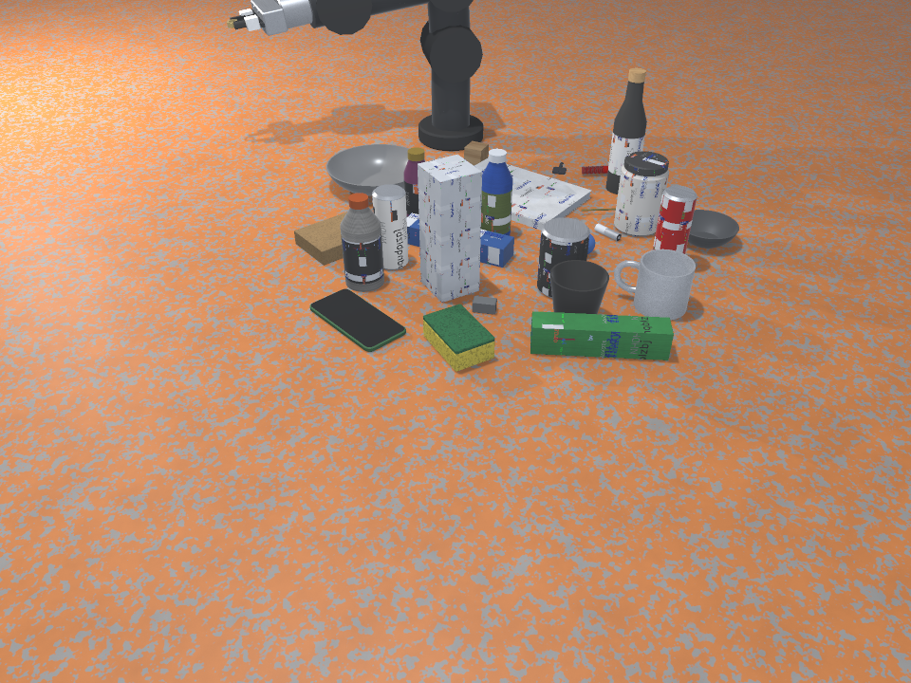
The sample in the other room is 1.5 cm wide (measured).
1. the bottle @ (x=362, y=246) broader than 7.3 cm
no
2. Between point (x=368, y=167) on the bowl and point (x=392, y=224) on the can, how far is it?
39.6 cm
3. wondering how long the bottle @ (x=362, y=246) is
15.7 cm
